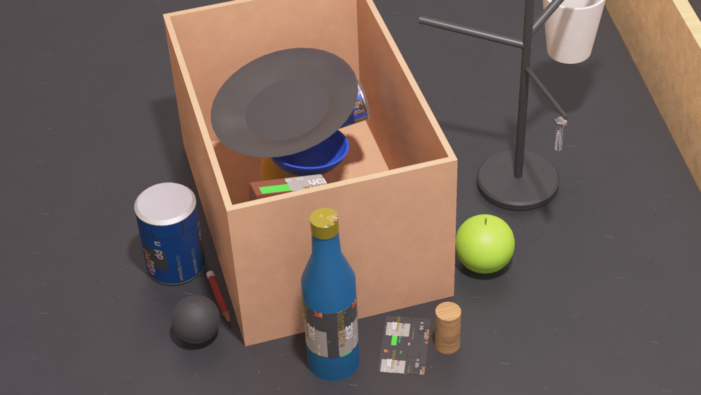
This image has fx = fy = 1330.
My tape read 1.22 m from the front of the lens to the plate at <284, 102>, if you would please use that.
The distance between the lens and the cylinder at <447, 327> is 1.12 m.
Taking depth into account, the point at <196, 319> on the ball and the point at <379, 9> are 0.53 m apart.
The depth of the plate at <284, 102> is 1.22 m.
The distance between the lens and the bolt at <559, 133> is 1.13 m.
